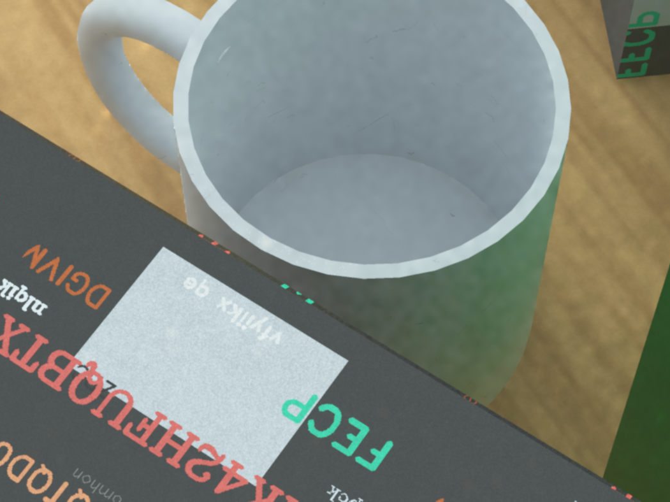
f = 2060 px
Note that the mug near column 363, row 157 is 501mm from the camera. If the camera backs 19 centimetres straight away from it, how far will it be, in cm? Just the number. 69.1
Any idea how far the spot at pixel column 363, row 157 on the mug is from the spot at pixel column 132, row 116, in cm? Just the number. 6
